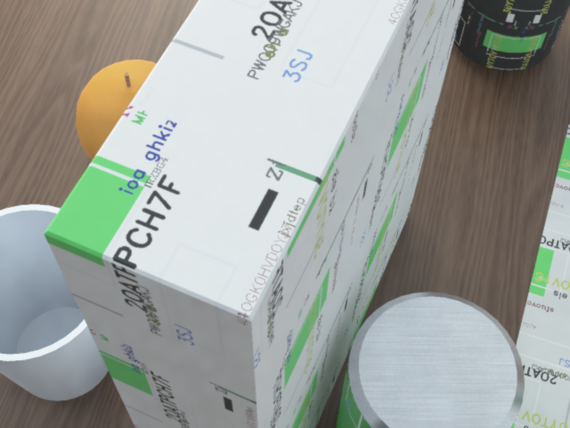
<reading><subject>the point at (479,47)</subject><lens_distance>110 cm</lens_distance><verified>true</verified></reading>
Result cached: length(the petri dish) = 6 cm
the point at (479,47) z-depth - 110 cm
